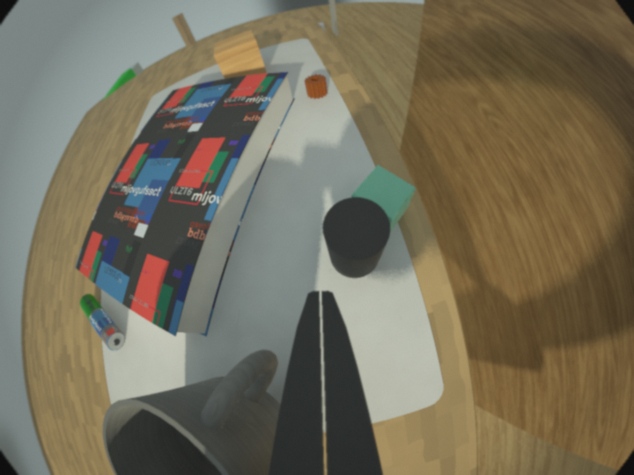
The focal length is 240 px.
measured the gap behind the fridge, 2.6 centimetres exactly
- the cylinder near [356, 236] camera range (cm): 11.1
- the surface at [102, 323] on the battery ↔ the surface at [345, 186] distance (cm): 24
